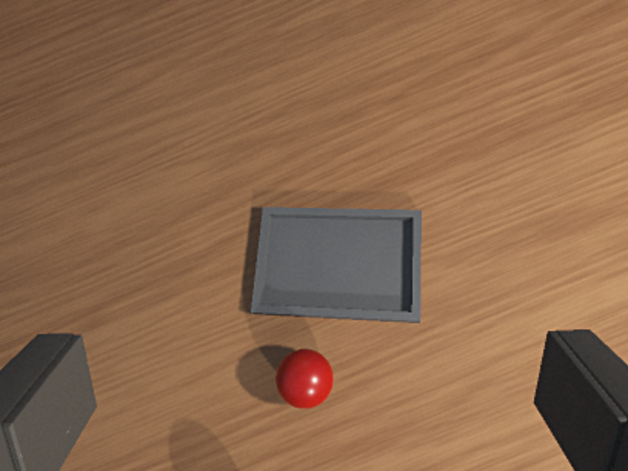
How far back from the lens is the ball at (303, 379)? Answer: roughly 346 millimeters
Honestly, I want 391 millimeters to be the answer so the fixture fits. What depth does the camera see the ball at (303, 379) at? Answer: roughly 346 millimeters
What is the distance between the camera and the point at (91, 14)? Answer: roughly 541 millimeters
